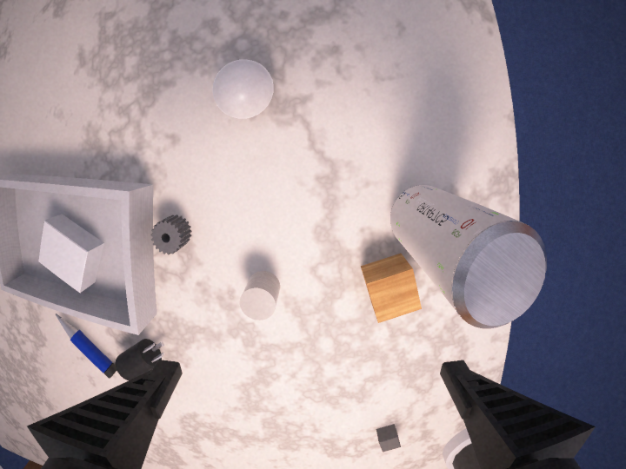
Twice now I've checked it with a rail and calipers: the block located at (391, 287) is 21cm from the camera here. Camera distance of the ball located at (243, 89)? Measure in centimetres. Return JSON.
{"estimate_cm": 17.1}
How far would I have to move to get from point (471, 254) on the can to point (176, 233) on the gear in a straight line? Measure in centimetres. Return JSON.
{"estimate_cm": 18.7}
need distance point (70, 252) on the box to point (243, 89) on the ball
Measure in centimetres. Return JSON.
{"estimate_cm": 18.9}
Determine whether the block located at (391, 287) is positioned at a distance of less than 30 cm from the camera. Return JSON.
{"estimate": true}
